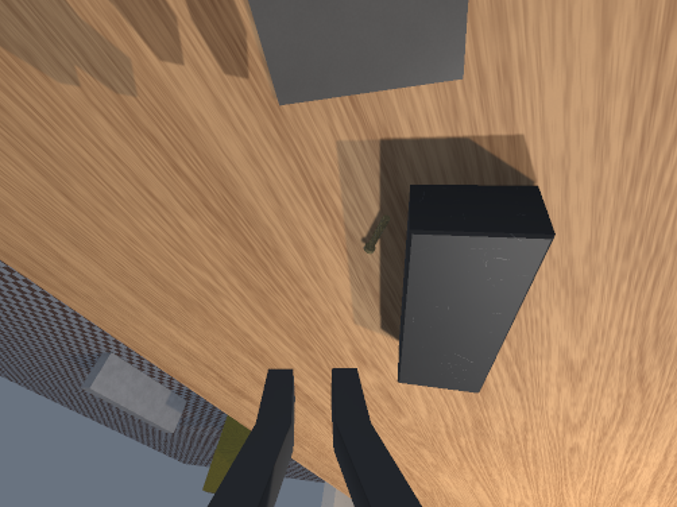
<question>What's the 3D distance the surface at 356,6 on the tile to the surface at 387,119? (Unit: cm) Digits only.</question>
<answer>4.3</answer>
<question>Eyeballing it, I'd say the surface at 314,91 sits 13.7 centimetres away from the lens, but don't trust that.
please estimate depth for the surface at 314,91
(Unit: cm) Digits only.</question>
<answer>14.1</answer>
